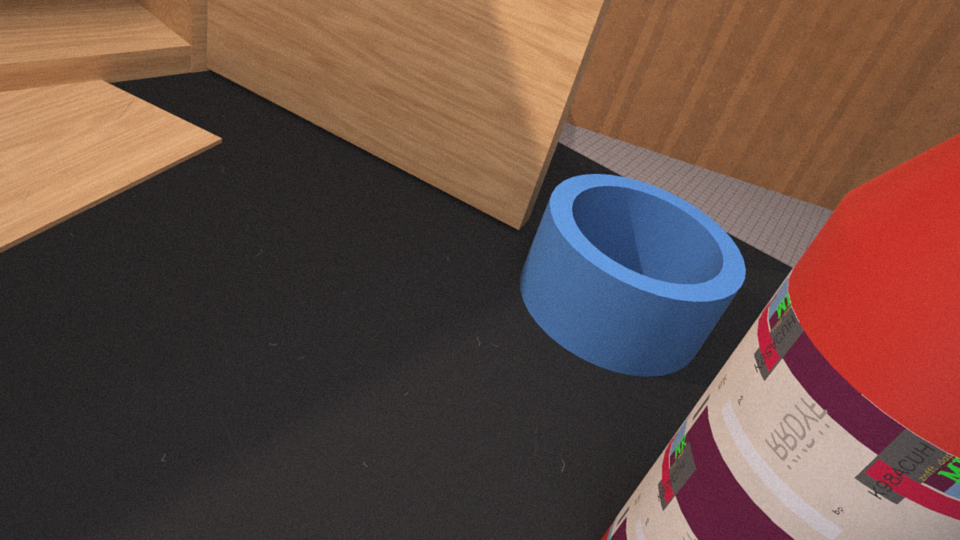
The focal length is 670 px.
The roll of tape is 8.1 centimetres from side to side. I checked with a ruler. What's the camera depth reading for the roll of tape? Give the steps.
Physical span = 8.1 cm (as stated)
Edge pixels: (536, 233), (718, 319)
Span in pixels = √((718 - 536)² + (319 - 233)²) = 201 px
Depth = focal length × physical span / span in pixels = 670 × 8.1 / 201 = 27.0 cm
